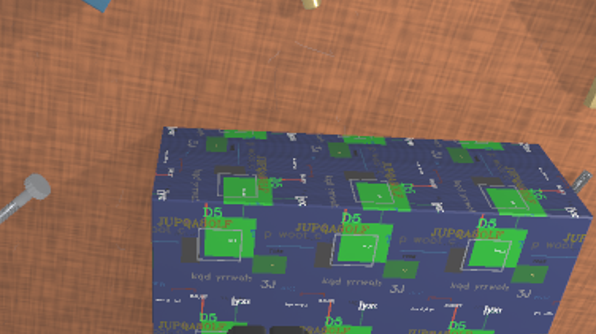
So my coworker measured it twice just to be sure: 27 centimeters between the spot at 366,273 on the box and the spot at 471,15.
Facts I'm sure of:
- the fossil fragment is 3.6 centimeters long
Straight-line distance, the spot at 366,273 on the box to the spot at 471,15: 27 centimeters.
